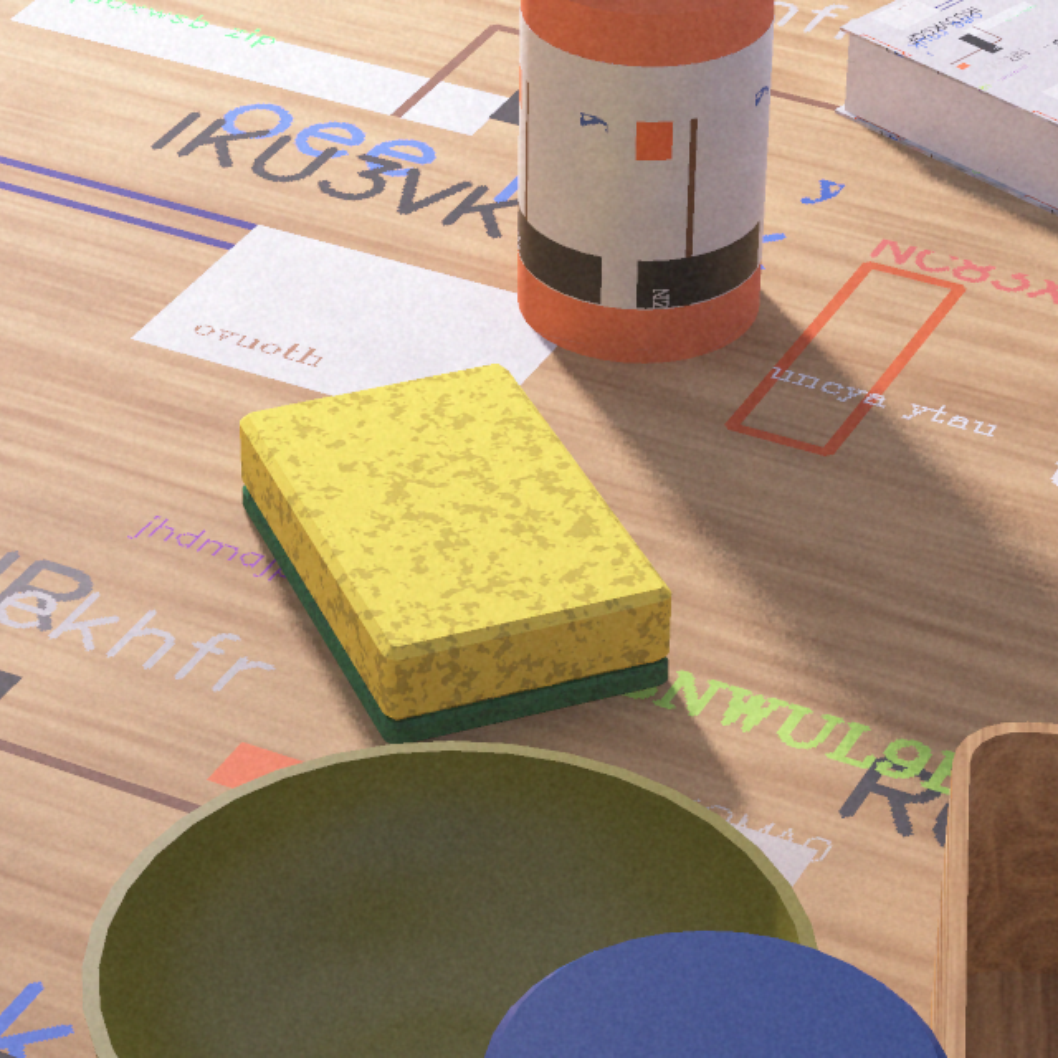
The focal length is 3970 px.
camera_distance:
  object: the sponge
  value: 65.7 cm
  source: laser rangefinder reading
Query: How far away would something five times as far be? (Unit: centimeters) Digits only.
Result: 328.5
